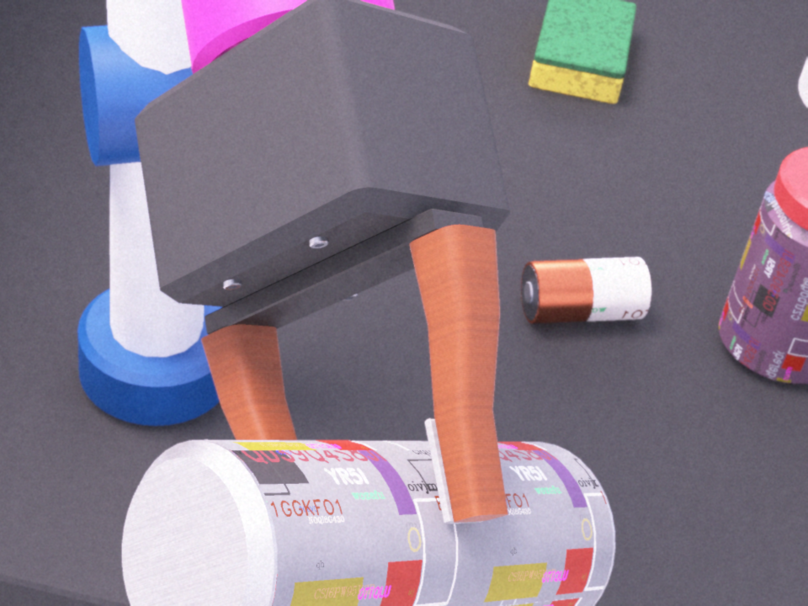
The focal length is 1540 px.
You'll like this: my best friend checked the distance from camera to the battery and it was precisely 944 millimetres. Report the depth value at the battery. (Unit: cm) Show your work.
Distance from the camera = 94.4 cm, as given
Answer: 94.4 cm
